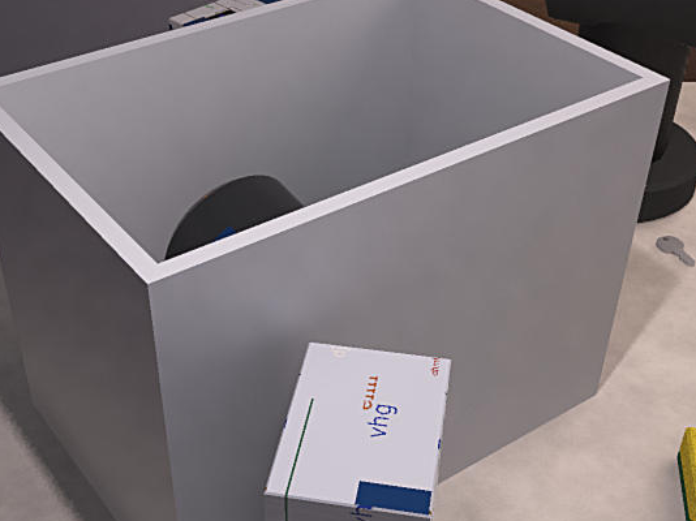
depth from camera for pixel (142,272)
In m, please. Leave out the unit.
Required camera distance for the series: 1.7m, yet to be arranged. 0.401
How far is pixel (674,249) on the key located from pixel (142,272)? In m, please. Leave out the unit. 0.516
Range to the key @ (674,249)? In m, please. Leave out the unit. 0.801
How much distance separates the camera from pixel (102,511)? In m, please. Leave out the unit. 0.583
